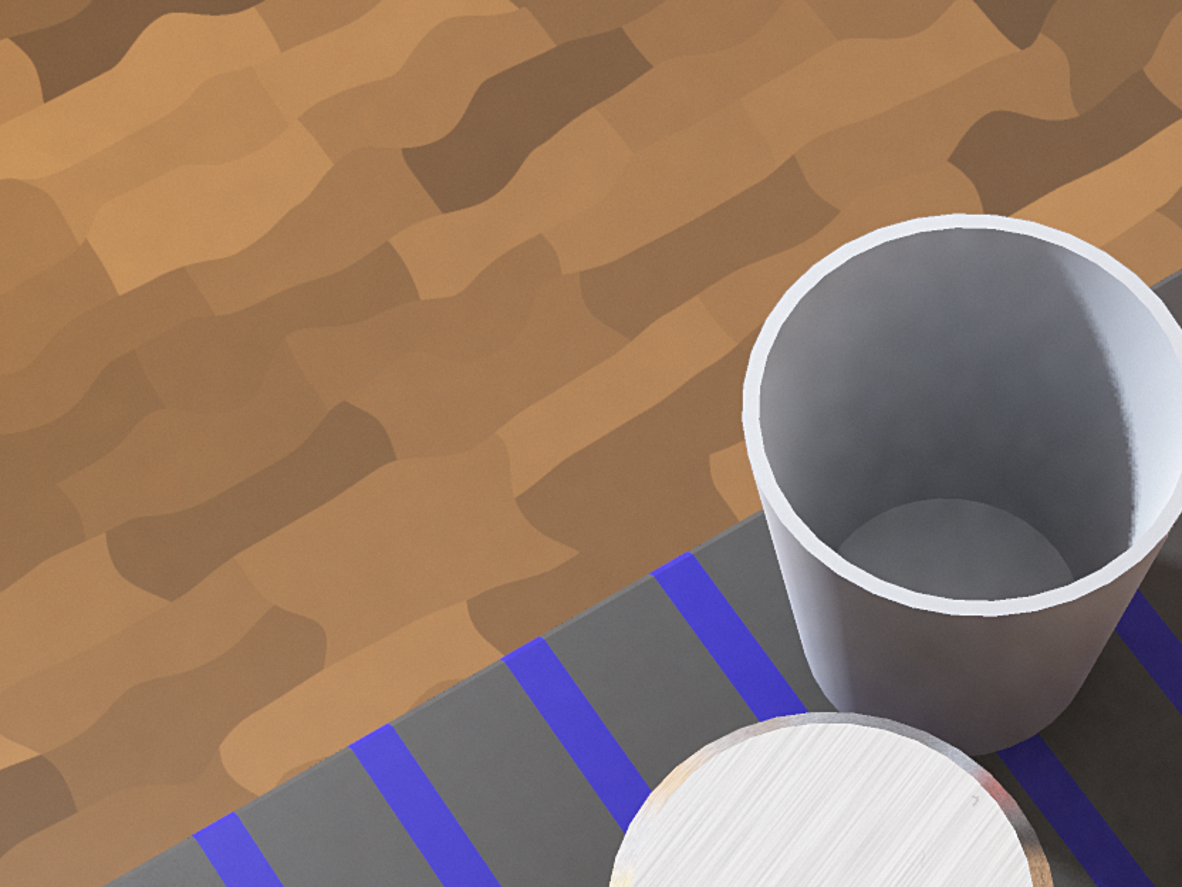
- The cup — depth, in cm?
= 80.9
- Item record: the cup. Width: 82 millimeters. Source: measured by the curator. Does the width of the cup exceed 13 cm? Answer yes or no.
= No.
